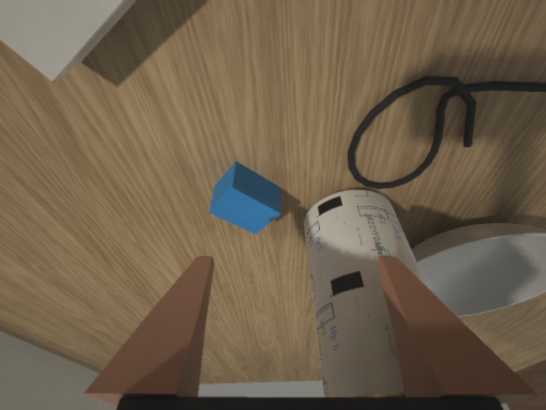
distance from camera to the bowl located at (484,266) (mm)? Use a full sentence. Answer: The distance from the camera to the bowl located at (484,266) is 252 mm.
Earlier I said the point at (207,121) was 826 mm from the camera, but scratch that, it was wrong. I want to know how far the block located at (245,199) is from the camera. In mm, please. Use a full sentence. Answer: Along the camera's viewing axis, the block located at (245,199) is 157 mm out.
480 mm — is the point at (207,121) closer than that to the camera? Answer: yes
